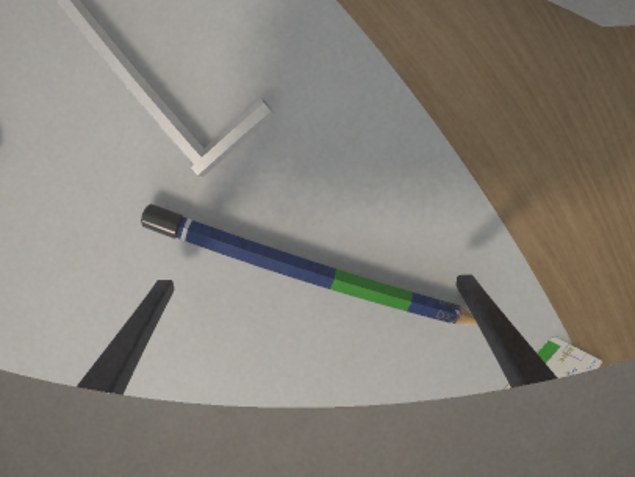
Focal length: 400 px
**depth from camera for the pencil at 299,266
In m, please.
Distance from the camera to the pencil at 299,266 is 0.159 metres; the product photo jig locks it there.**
Relative to the camera, the pencil at 299,266 sits at a depth of 0.159 metres.

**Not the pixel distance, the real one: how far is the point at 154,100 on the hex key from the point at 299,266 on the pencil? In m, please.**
The straight-line distance between the point at 154,100 on the hex key and the point at 299,266 on the pencil is 0.085 metres.

